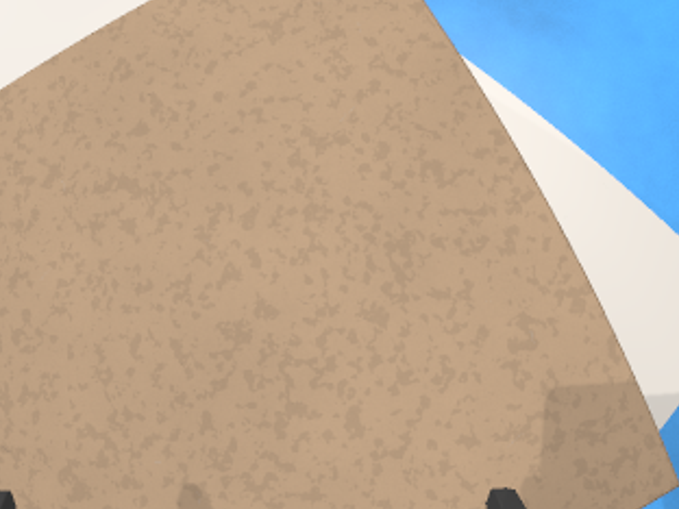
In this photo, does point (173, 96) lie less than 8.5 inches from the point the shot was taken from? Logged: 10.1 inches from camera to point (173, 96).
No
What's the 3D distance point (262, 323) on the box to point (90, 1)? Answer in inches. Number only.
10.7
